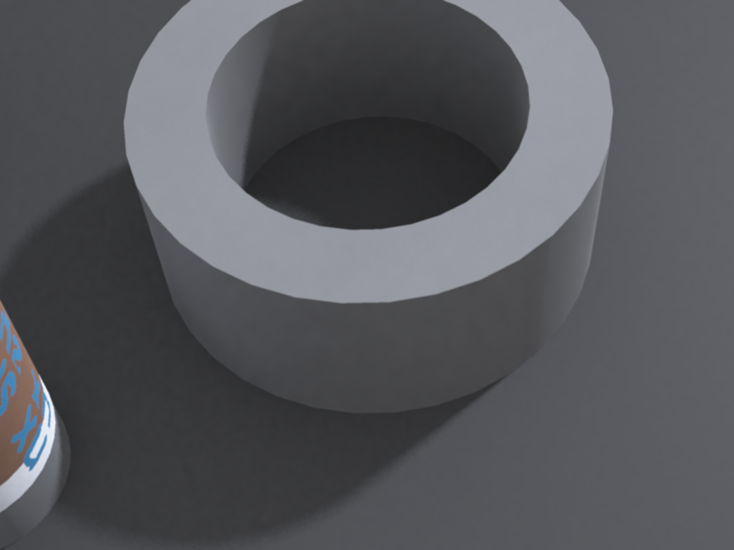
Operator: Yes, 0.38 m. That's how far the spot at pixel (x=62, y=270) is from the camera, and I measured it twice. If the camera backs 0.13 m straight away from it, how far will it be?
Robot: That would be 0.51 m.
